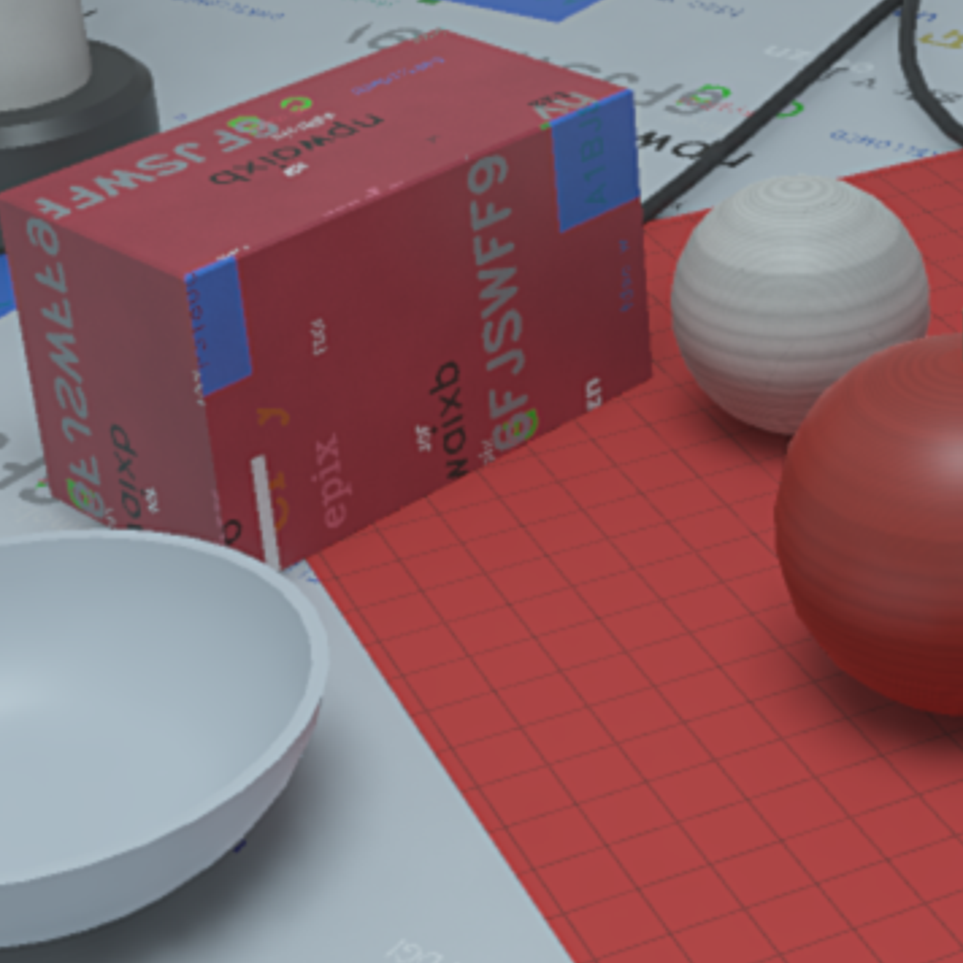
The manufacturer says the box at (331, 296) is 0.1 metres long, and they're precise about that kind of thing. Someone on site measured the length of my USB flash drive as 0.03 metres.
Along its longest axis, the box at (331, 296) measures 0.1 metres.
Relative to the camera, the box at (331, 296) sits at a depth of 0.4 metres.
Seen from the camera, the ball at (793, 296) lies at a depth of 0.42 metres.
